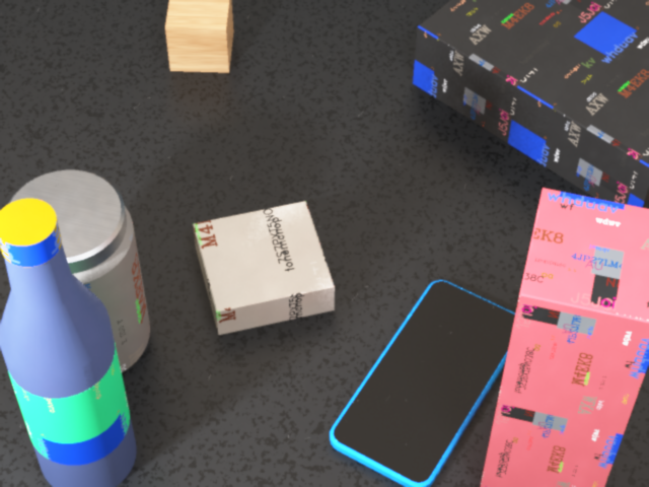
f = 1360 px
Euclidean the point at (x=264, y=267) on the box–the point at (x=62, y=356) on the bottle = 21 cm
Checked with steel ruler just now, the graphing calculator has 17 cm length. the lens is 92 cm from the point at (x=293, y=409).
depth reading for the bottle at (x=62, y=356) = 76 cm
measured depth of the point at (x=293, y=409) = 92 cm
